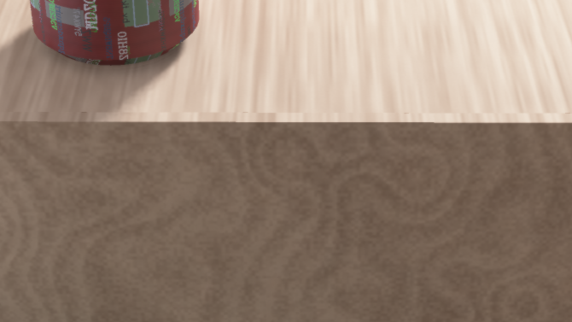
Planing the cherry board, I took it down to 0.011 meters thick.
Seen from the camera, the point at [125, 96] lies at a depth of 0.52 meters.
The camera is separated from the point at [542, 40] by 0.56 meters.
